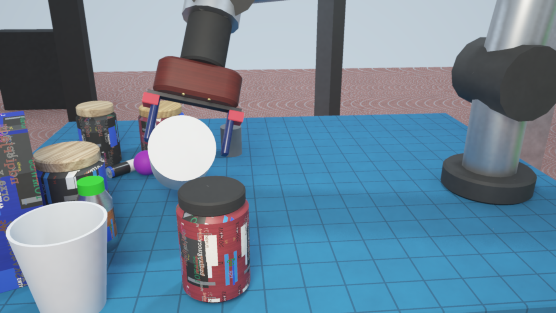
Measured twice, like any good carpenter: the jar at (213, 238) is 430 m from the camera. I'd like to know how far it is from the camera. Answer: Roughly 432 mm. The 430 m figure must have the wrong number or unit.
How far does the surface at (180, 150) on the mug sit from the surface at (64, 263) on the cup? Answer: Around 191 mm
